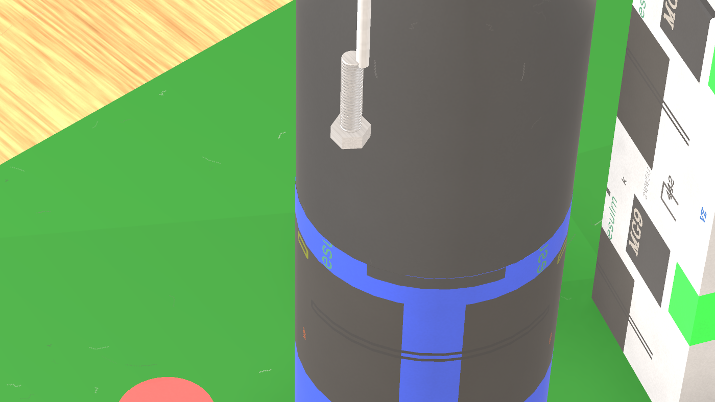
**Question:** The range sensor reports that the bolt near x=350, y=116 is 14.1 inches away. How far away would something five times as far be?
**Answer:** 70.5 inches

